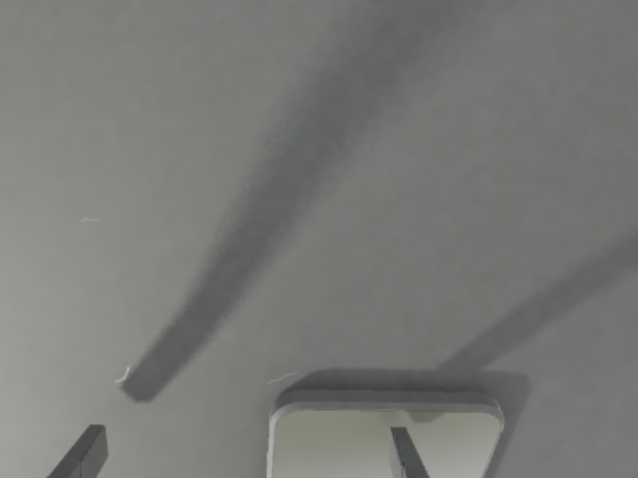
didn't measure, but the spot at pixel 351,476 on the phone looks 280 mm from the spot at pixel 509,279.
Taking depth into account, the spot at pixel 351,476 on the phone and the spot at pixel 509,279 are 87 mm apart.
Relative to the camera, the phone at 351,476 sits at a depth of 181 mm.
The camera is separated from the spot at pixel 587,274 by 155 mm.
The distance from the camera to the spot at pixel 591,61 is 124 mm.
